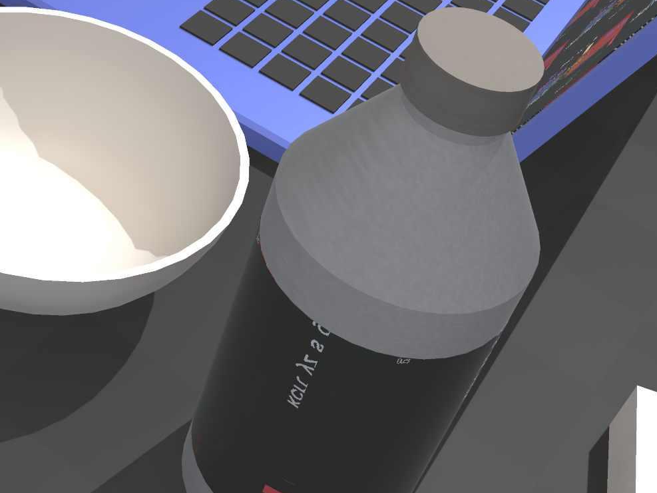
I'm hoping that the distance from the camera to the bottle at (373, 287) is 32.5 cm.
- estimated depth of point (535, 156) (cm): 56
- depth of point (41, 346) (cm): 41.7
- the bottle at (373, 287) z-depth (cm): 30.5
